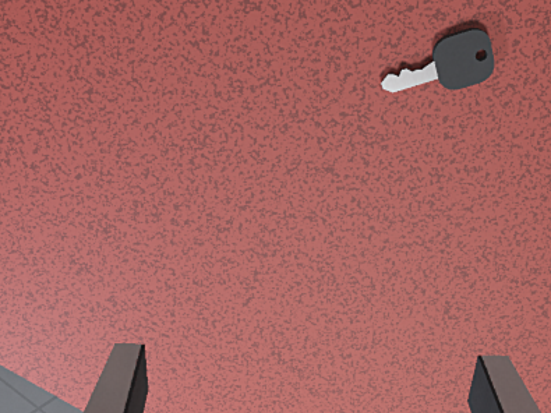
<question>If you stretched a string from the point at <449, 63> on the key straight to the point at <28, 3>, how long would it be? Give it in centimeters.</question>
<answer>around 14.6 centimeters</answer>
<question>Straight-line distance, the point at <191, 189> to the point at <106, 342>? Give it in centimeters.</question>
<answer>around 9 centimeters</answer>
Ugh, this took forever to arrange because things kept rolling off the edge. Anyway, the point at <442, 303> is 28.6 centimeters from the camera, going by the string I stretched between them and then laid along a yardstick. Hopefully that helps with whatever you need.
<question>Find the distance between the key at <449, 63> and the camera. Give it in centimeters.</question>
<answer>around 23.3 centimeters</answer>
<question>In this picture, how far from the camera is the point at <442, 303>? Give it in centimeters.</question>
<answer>28.6 centimeters</answer>
